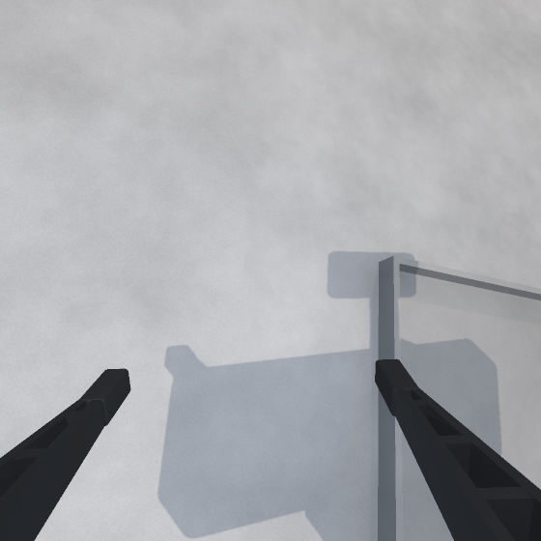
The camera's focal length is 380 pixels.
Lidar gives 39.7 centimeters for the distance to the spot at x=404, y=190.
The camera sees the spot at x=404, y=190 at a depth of 39.7 centimeters.
